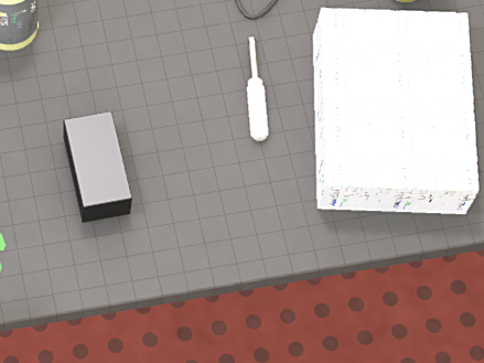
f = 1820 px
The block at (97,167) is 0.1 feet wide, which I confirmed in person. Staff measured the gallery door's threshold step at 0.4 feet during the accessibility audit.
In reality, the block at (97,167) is 0.1 feet wide.
